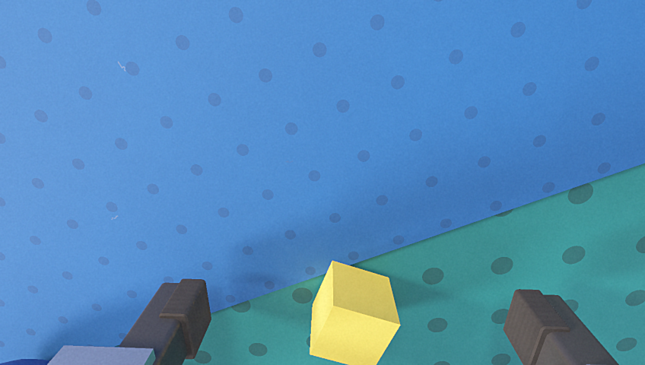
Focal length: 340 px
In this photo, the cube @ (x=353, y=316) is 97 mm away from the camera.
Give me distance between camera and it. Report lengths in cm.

9.7 centimetres

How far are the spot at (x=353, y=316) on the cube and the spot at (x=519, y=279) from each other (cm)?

about 6.4 centimetres

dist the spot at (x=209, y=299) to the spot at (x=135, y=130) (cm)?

about 6.4 centimetres

